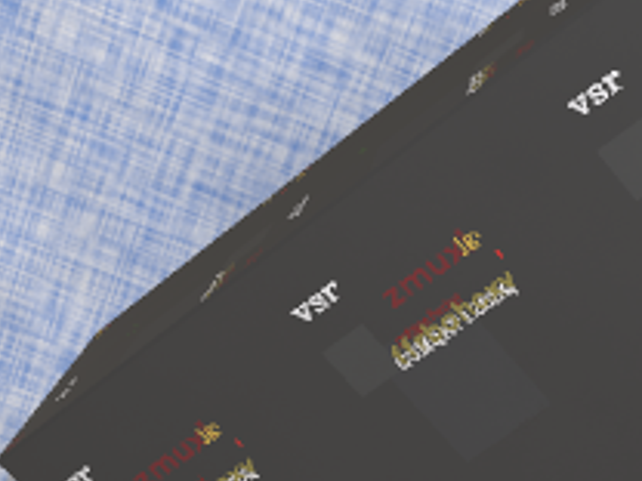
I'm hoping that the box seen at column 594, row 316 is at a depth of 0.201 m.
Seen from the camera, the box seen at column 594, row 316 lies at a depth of 0.178 m.
